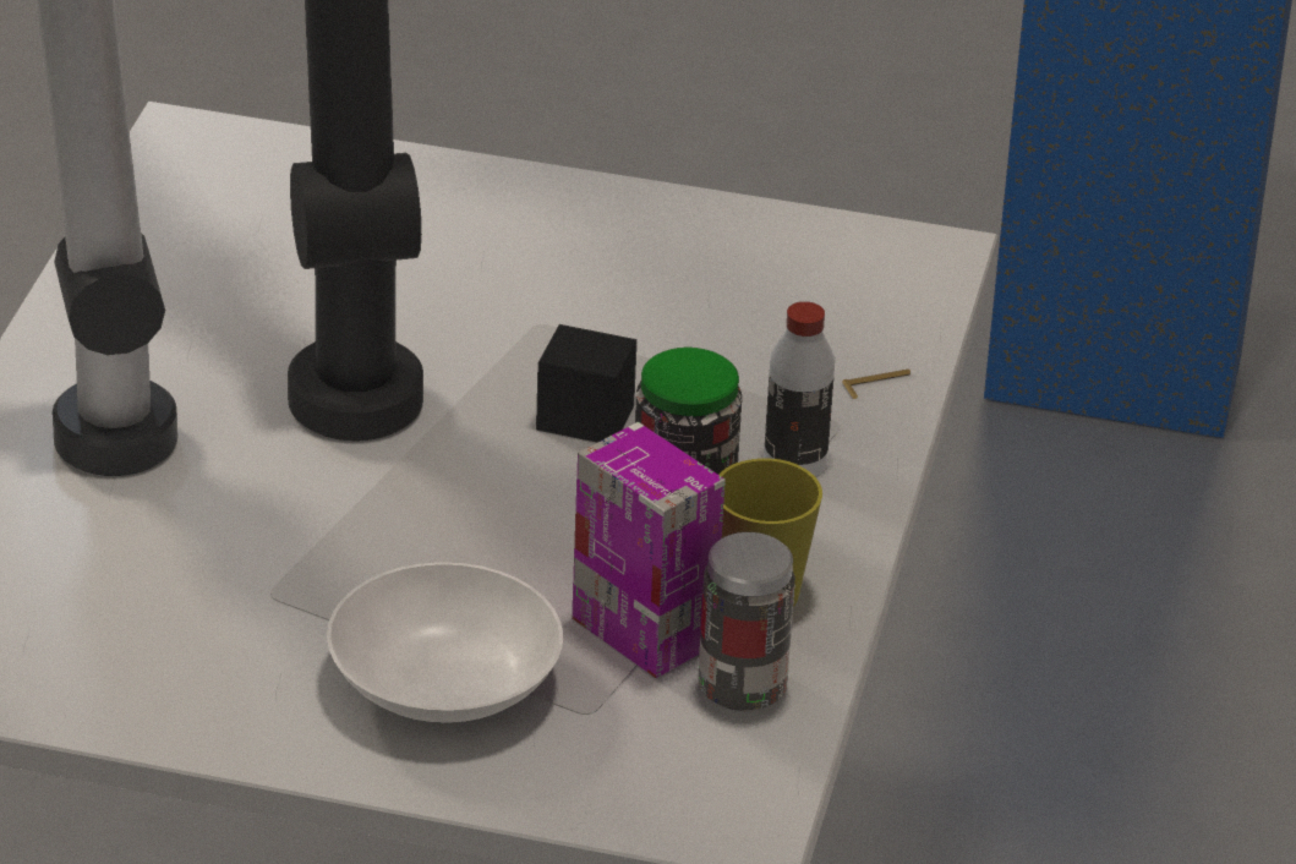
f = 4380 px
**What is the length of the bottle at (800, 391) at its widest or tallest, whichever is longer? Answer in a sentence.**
That's around 0.14 meters.

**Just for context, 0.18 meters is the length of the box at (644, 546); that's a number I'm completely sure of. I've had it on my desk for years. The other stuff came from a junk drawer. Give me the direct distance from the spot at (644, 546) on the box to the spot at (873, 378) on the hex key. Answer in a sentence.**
It comes to 0.44 meters.

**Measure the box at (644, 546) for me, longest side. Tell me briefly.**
0.18 meters end to end.

